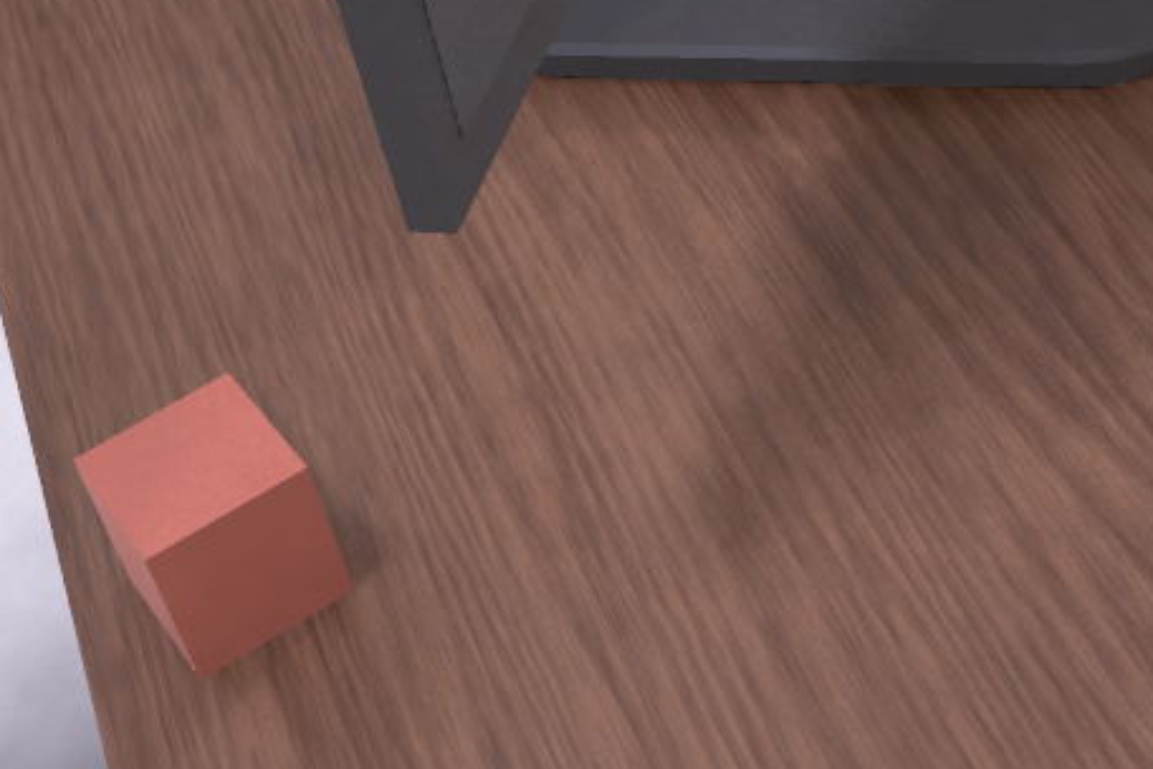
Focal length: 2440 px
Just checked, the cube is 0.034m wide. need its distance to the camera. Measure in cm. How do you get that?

Physical size = 3.4 cm, as given
Opposite edges: (130, 573), (308, 471)
Size in the image = sqrt((308 - 130)^2 + (573 - 471)^2) = 205 px
Distance from the camera = focal length * physical size / size in the image = 2440 * 3.4 / 205 = 40.5 cm
